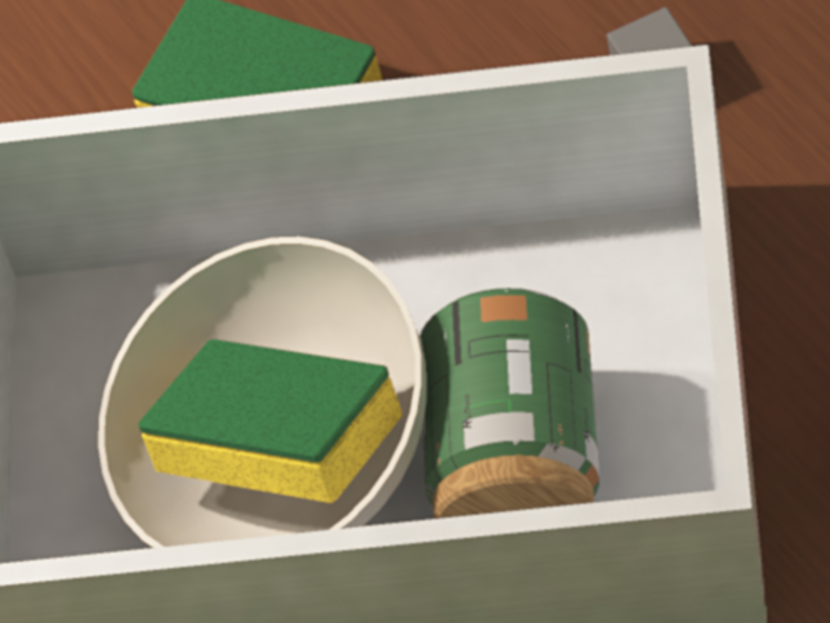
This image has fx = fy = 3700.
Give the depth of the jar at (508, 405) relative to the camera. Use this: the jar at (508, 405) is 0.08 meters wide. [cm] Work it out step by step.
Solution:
Actual size ≈ 8.0 cm (as stated)
Opposite edges: (425, 406), (593, 394)
Size in the image = √((593 - 425)² + (406 - 394)²) = 168 px
Depth = focal length × actual size / size in the image = 3700 × 8.0 / 168 = 176.2 cm
